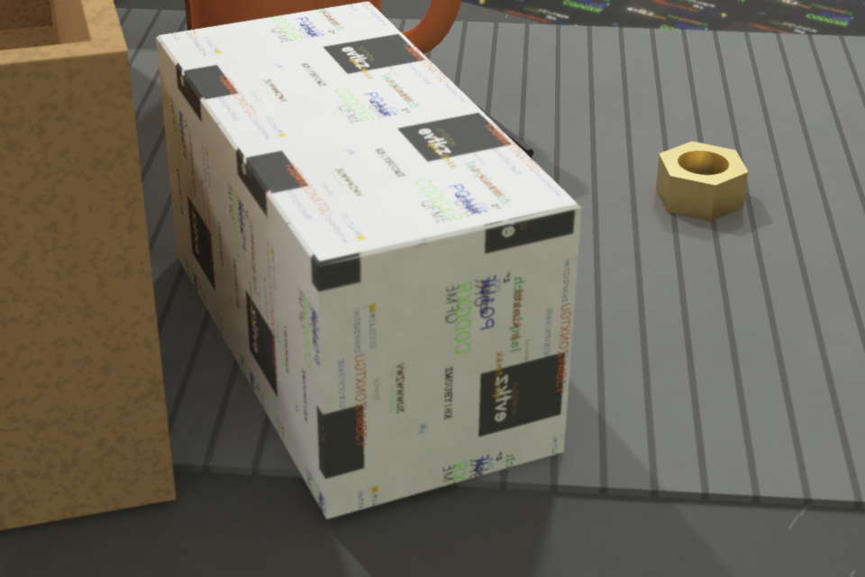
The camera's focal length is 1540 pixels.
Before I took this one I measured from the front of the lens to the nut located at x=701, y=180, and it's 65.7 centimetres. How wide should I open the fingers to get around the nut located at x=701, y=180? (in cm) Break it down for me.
Distance from the camera = 65.7 cm (given)
Edges: (658, 172), (746, 190)
Size in the image = √((746 - 658)² + (190 - 172)²) = 90 px
Real size = distance from the camera × size in the image / focal length = 65.7 × 90 / 1540 = 3.8 cm
